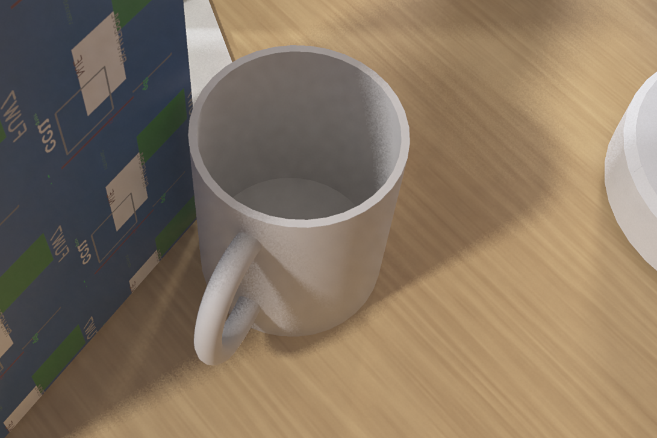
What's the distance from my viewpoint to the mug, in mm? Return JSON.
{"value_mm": 429}
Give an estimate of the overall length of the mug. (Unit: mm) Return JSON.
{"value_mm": 119}
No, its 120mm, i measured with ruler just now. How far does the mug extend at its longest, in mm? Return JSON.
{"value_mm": 120}
